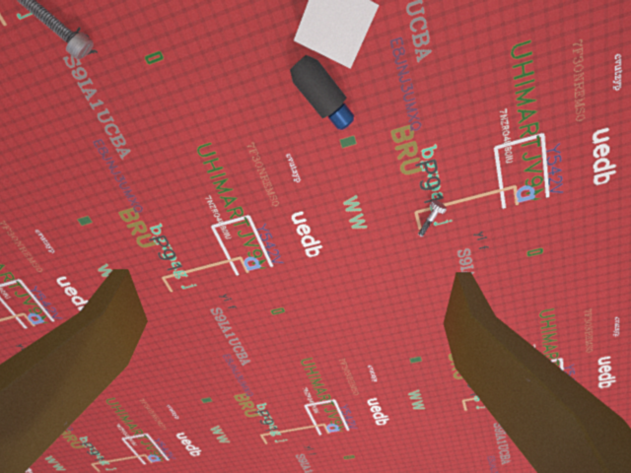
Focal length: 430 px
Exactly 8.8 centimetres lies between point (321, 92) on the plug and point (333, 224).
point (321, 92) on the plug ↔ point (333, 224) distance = 8.8 centimetres.
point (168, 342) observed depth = 34.1 centimetres.
